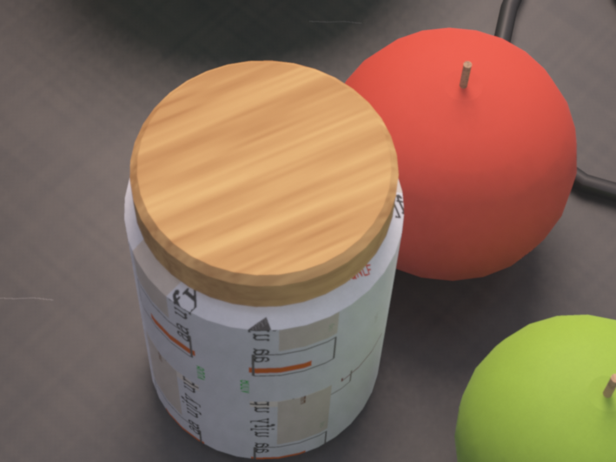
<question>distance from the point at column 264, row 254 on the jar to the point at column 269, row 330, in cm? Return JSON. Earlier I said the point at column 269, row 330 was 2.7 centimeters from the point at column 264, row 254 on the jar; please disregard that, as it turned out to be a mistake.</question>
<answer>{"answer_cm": 2.3}</answer>
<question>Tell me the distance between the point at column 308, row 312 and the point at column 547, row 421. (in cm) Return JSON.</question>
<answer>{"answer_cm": 7.5}</answer>
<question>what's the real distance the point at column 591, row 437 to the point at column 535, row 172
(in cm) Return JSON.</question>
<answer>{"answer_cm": 8.6}</answer>
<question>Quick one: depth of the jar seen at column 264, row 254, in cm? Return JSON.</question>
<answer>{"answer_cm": 33}</answer>
